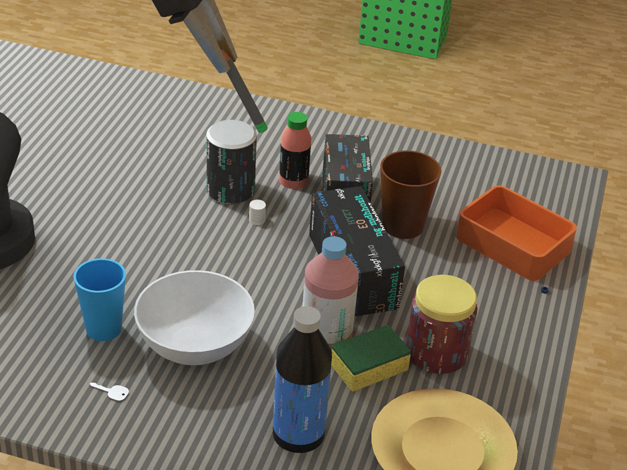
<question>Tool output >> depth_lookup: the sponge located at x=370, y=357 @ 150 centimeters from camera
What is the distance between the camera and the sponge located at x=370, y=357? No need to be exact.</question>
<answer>150 centimeters</answer>
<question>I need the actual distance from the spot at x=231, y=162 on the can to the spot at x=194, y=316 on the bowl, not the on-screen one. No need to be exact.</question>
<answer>27 centimeters</answer>
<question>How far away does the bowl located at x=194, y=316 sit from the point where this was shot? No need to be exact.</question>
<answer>158 centimeters</answer>
